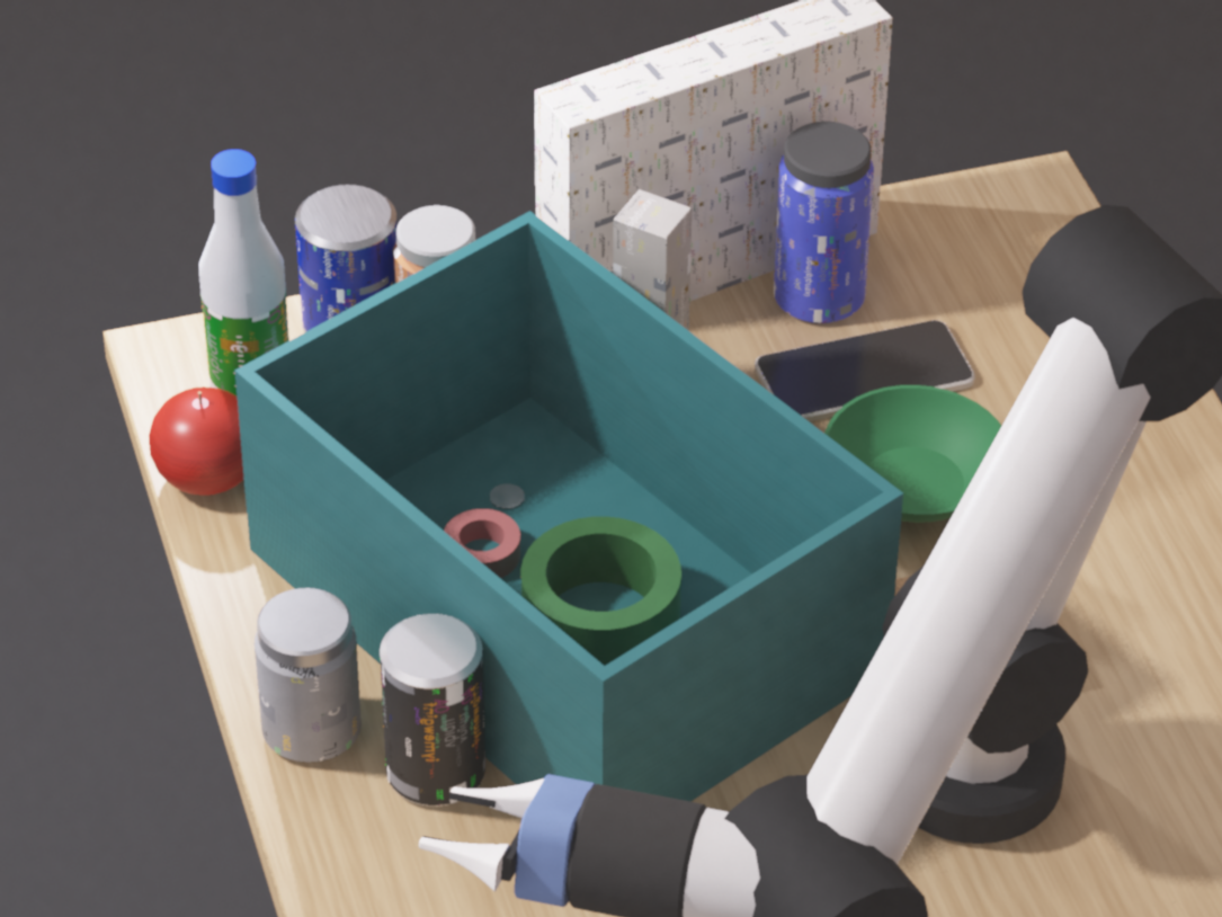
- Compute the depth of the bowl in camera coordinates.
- About 2.76 meters.
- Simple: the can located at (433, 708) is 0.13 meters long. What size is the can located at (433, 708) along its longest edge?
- 0.13 meters.
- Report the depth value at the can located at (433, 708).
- About 2.4 meters.
